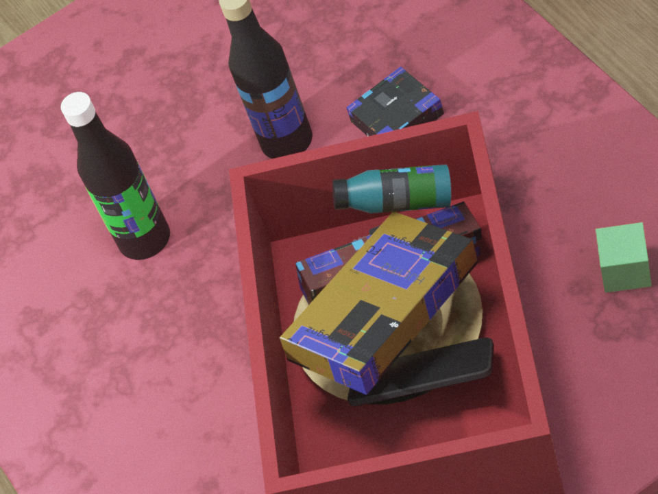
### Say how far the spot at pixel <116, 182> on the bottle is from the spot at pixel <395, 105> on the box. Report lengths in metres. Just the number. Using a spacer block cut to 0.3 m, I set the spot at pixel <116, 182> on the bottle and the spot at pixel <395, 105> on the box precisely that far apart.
0.3

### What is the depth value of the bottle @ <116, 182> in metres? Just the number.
1.7

